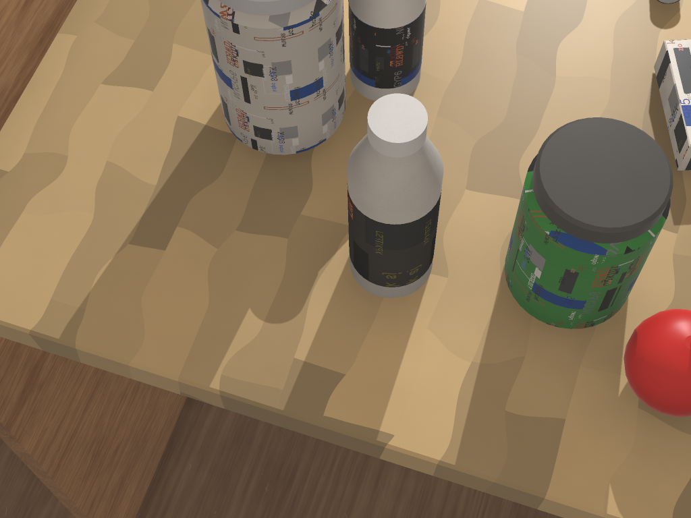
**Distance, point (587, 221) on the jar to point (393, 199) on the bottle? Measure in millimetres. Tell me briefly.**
~99mm

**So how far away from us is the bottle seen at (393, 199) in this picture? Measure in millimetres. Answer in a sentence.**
That's 554mm.

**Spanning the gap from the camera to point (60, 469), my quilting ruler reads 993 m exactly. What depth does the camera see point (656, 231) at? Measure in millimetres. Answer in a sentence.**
The depth is 557mm.

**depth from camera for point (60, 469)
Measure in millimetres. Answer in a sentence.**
I think there's been a mix-up: it looks like 993mm, not 993 m.

